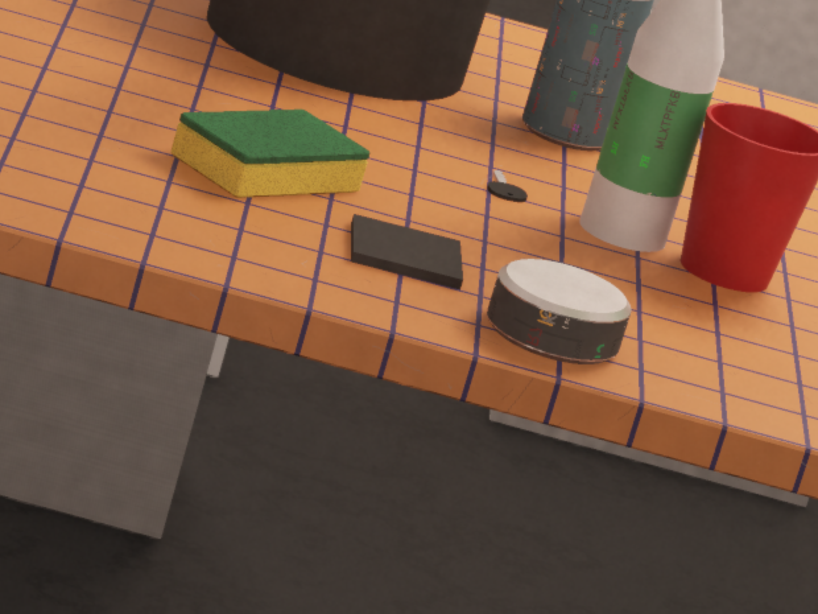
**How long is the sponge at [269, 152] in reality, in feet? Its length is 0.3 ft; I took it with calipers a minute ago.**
0.3 ft

